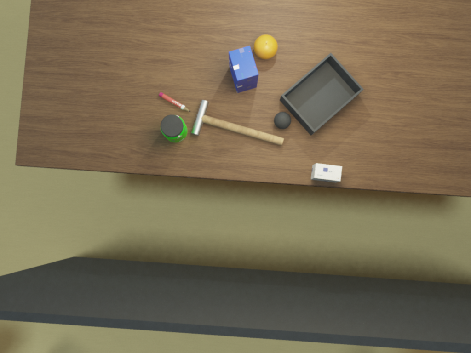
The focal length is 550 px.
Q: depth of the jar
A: 1.62 meters.
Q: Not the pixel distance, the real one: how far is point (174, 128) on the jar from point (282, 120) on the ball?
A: 0.34 meters.
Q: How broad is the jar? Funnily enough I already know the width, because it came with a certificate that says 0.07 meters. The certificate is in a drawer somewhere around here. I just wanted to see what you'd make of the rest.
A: 0.07 meters.
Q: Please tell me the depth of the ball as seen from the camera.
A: 1.7 meters.
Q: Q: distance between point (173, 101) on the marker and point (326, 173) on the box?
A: 0.53 meters.
